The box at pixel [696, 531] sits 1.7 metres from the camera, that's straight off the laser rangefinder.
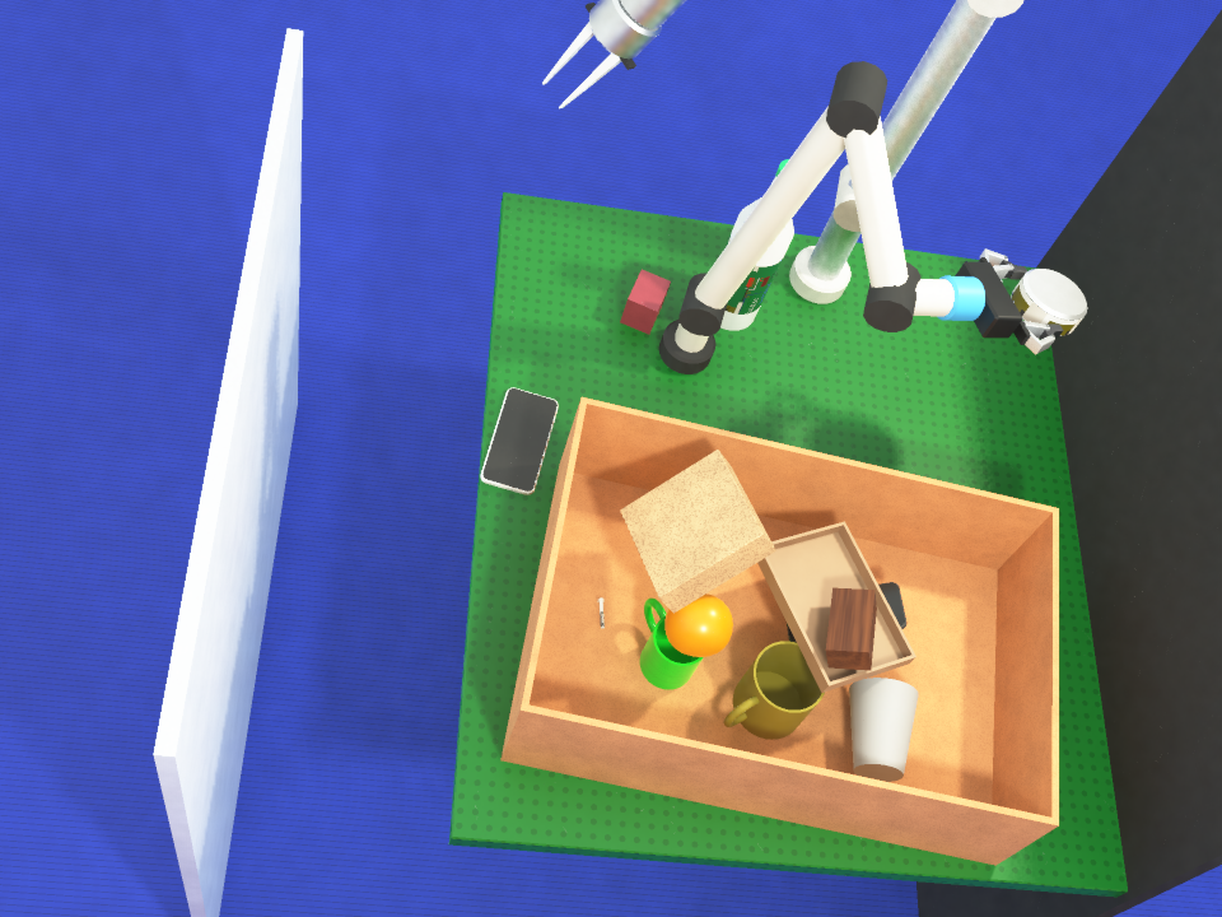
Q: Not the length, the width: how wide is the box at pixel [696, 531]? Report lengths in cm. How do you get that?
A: Depth = 170.0 cm (your figure)
Edges: (644, 562), (748, 499)
Size in the image = sqrt((748 - 644)**2 + (562 - 499)**2) = 122 px
Focal length ~ 1510 px
Physical size = depth * size in the image / focal length = 170.0 * 122 / 1510 = 13.7 cm
